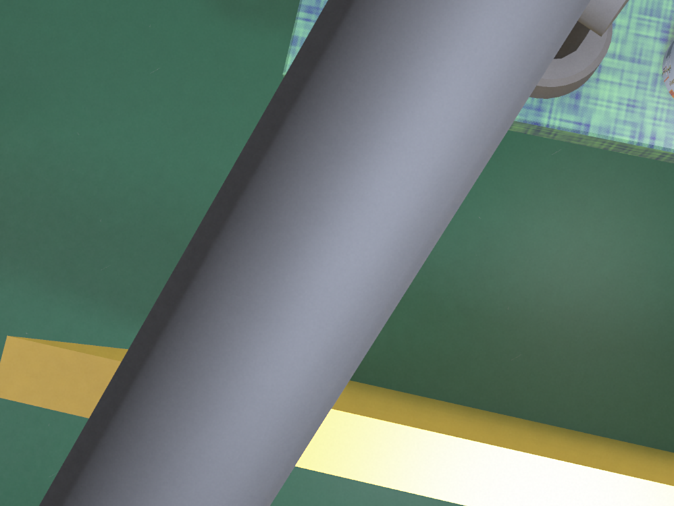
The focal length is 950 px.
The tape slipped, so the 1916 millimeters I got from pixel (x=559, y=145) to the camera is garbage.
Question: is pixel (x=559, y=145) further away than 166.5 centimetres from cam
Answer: no

